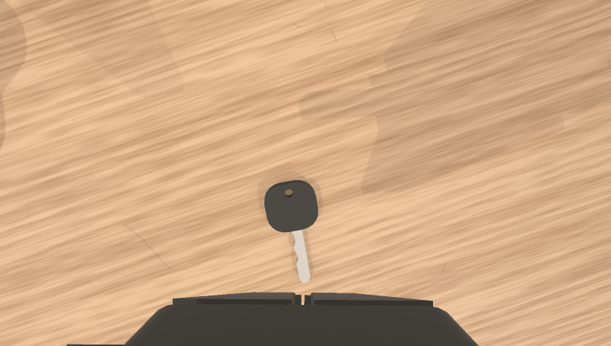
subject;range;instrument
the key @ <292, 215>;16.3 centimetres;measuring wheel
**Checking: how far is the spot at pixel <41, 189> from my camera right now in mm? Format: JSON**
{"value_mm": 152}

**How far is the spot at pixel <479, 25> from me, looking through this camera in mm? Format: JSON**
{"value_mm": 148}

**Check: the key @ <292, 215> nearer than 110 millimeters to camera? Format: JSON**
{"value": false}

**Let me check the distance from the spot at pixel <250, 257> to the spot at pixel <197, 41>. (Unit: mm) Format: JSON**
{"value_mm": 91}

